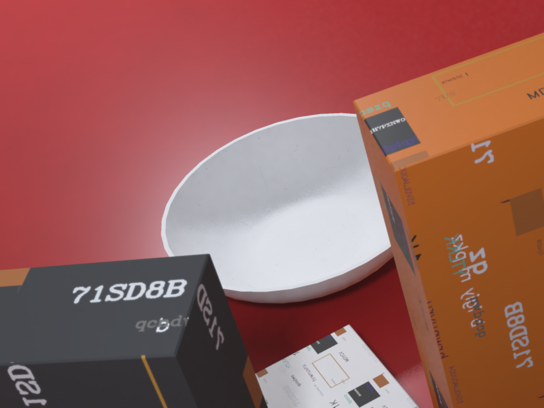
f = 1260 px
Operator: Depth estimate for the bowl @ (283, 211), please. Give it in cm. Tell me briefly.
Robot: Somewhere near 88.9 cm.
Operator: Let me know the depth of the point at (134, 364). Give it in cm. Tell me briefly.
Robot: The depth is 49.8 cm.
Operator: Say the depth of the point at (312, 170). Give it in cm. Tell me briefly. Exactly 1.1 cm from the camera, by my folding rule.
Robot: It looks closer to 90.2 cm, so I'd double-check that 1.1 cm.
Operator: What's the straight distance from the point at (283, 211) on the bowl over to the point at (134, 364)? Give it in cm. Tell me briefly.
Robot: About 40 cm, straight-line.
